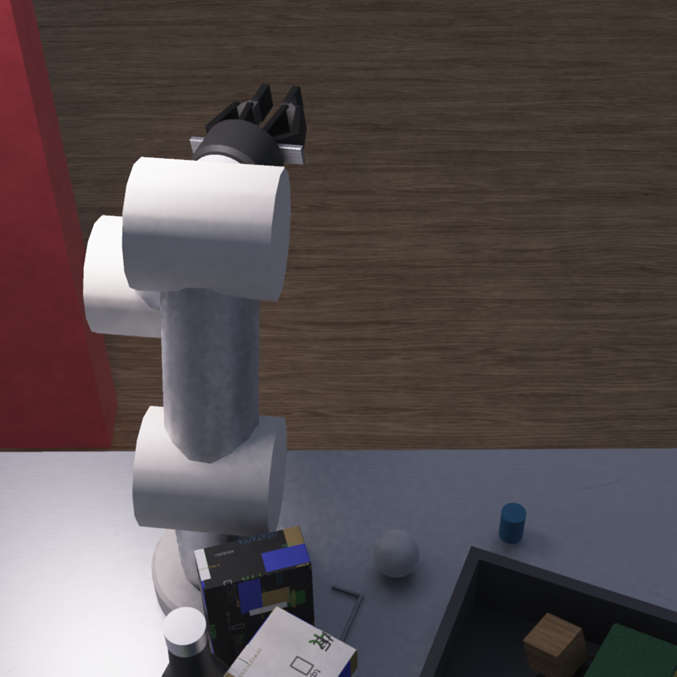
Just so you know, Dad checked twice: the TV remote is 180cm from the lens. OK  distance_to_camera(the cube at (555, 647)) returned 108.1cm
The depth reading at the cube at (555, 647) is 108.1cm.
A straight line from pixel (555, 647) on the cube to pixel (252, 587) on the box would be 25.6cm long.
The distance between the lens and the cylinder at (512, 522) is 121.8cm.
